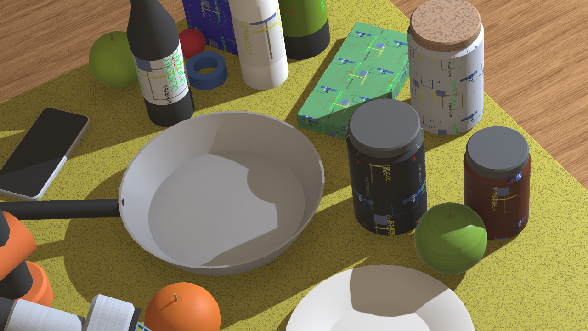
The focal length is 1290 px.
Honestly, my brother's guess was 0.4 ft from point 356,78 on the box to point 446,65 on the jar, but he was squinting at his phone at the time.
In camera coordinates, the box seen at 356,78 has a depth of 5.3 ft.
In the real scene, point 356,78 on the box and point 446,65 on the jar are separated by 0.6 ft, point to point.
